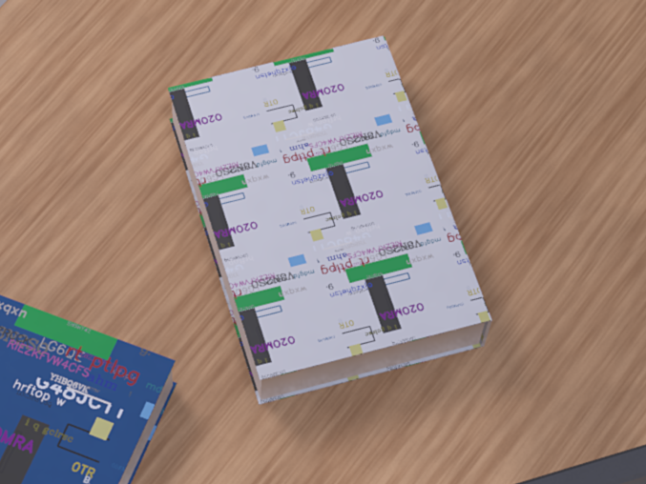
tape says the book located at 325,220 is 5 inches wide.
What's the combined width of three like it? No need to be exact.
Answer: 15 inches
